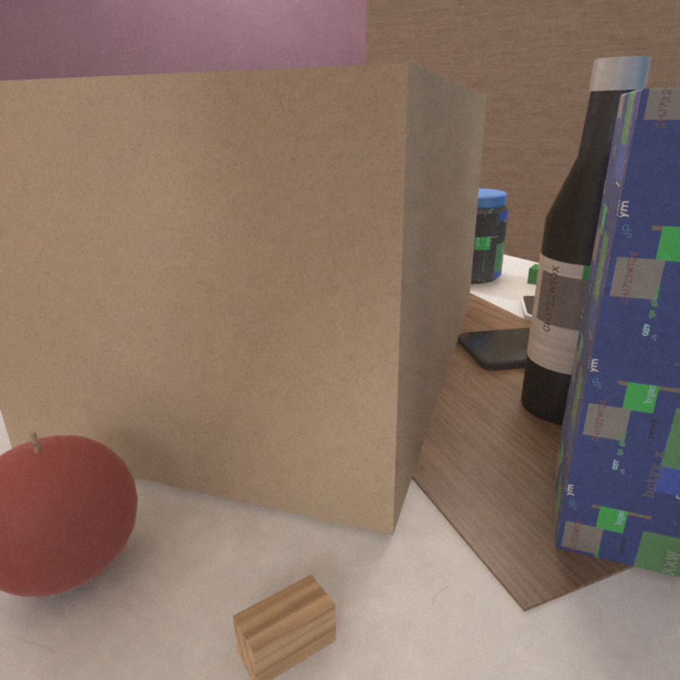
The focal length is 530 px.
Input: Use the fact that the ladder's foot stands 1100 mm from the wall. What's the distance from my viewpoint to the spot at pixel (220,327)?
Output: 262 mm
